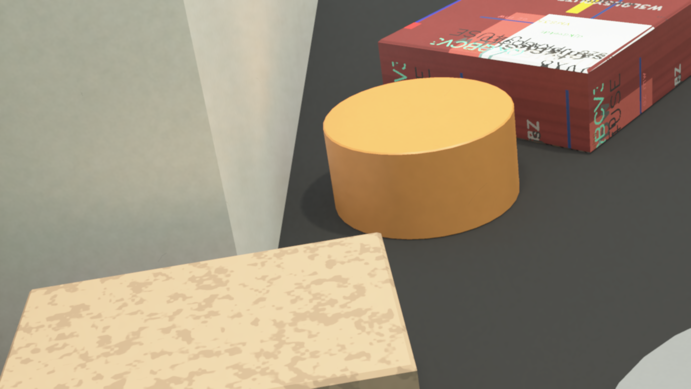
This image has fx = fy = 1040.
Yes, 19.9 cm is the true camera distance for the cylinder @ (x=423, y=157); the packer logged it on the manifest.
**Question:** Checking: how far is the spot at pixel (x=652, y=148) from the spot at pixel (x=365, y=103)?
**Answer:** around 6.4 cm

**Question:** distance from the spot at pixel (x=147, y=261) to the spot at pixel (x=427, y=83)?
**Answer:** around 8.7 cm

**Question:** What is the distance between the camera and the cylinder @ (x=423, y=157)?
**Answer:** 19.9 cm

